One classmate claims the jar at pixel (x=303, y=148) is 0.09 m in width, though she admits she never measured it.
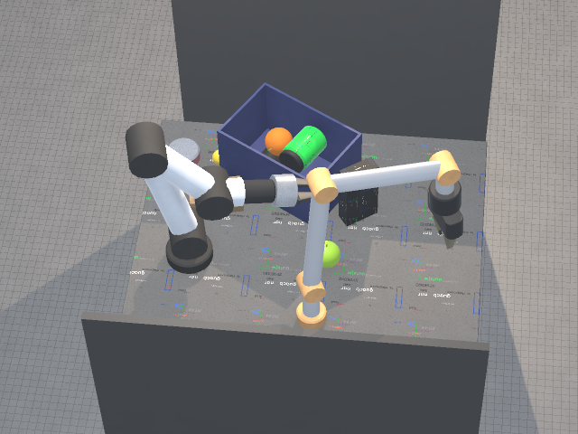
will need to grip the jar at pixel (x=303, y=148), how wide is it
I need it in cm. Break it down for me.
Distance ≈ 412.7 cm
Opposite edges: (292, 139), (313, 159)
Apparent span = √((313 − 292)² + (159 − 139)²) = 29 px
Focal length ≈ 1660 px
Physical span = distance × apparent span ÷ focal length = 412.7 × 29 ÷ 1660 = 7.2 cm
